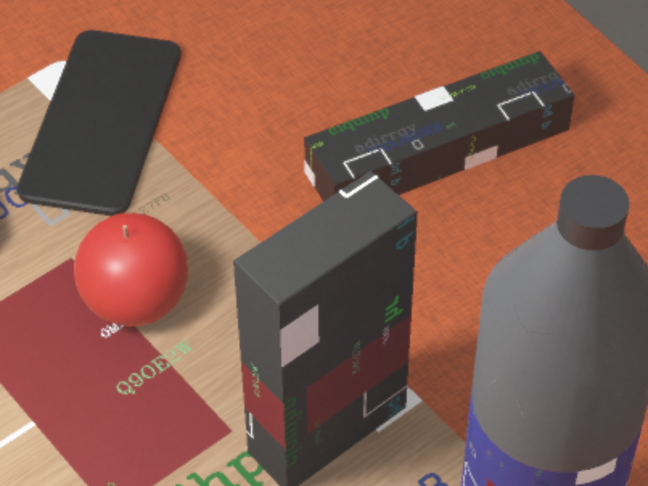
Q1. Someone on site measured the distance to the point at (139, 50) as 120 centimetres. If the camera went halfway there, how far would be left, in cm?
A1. 60 centimetres.

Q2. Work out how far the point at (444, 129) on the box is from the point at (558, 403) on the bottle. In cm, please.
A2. Around 36.3 centimetres.

